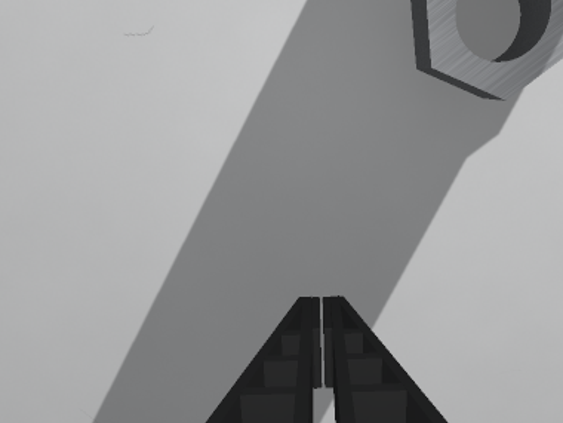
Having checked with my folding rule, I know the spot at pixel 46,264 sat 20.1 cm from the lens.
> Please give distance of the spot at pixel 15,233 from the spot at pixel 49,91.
Straight line: 5.3 cm.
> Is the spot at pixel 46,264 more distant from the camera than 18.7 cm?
yes
